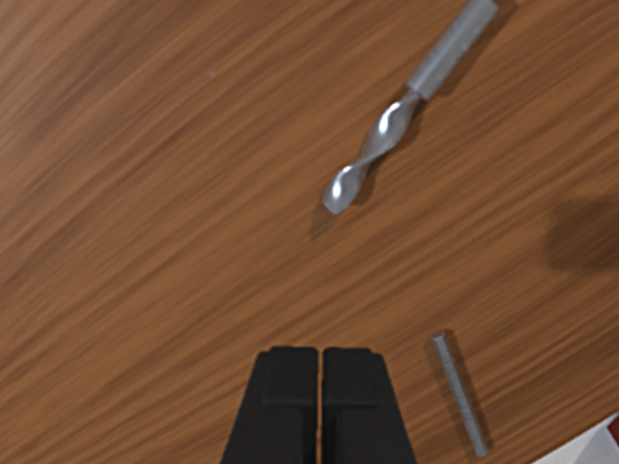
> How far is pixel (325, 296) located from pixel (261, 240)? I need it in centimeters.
2.9 centimeters
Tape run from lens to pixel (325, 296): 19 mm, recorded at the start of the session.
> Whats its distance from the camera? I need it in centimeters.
Roughly 19.4 centimeters. The 19 mm figure must have the wrong number or unit.
